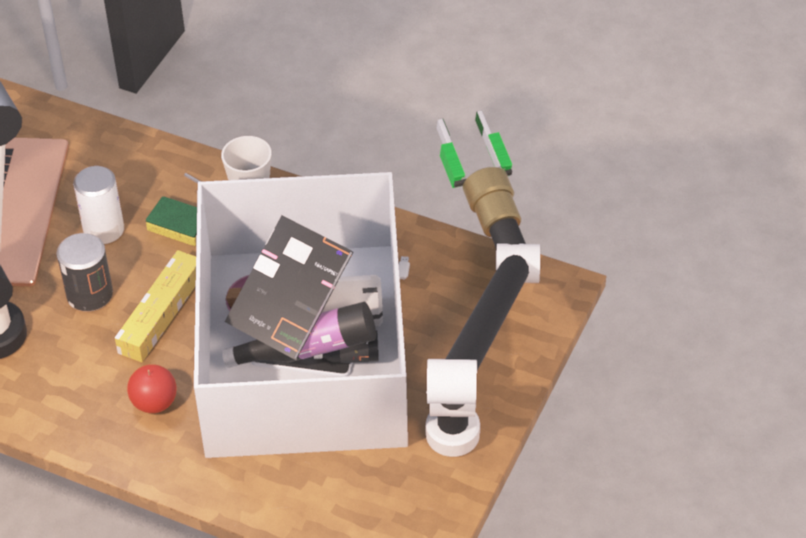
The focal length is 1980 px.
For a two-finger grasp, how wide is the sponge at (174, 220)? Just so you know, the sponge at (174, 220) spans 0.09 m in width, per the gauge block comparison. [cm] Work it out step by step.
Actual span: about 9.0 cm, as given
There's nothing to calculate: the width is 9.0 cm.
